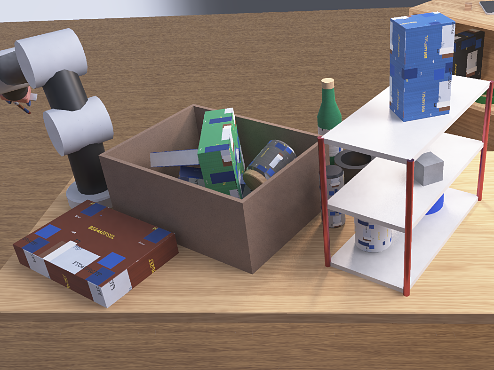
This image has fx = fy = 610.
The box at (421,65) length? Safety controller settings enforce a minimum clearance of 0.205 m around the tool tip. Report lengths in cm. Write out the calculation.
Depth ≈ 109.1 cm
Opposite edges: (421, 118), (422, 14)
Apparent size = √((422 − 421)² + (118 − 14)²) = 104 px
Actual size = depth × apparent size / focal length = 109.1 × 104 / 610 = 18.6 cm
